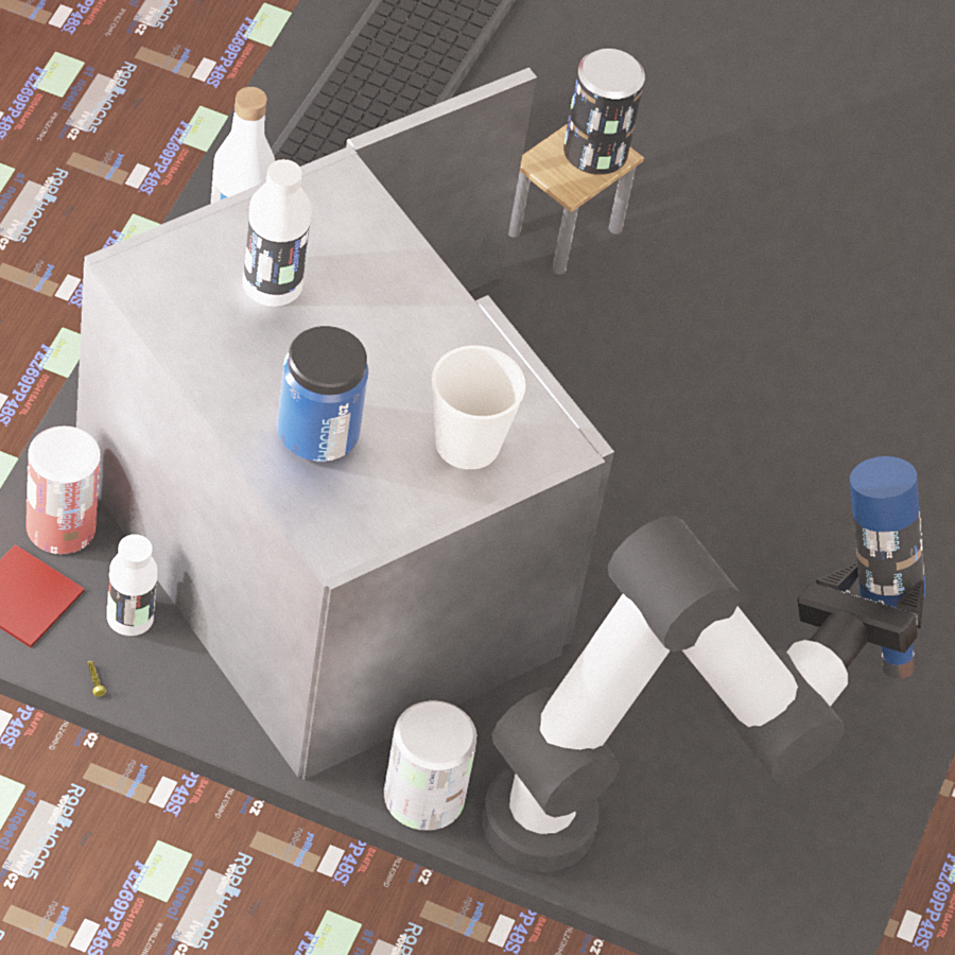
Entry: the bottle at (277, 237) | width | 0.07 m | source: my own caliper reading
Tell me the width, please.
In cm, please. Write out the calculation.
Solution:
Actual size = 7.0 cm (from the question)
Answer: 7.0 cm
